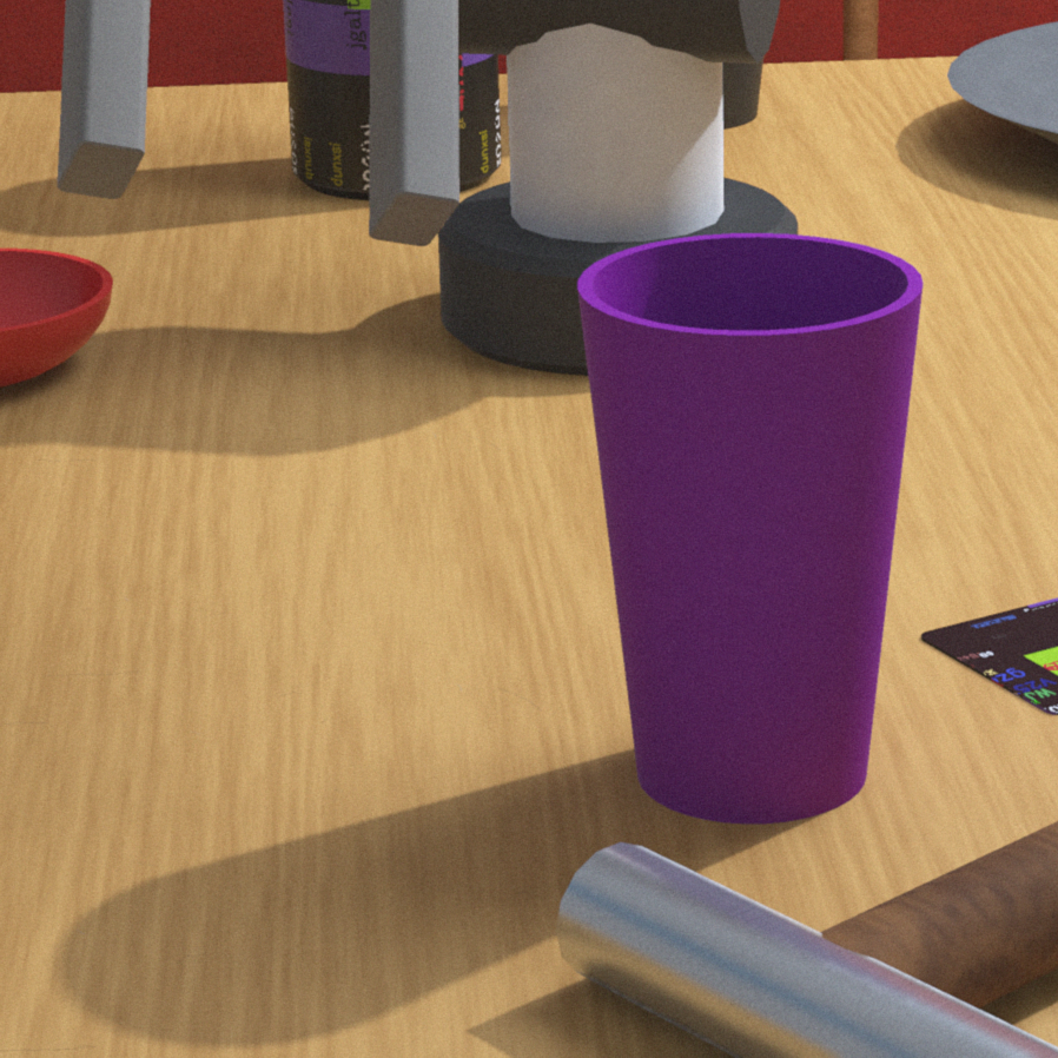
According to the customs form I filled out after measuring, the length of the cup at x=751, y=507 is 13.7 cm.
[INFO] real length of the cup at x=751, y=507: 13.7 cm
